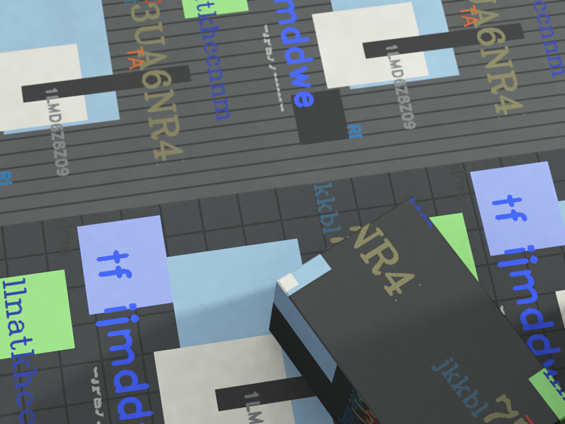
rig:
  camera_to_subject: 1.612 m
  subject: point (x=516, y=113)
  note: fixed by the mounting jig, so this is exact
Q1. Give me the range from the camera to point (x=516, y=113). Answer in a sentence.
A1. It's 1.612 m away.

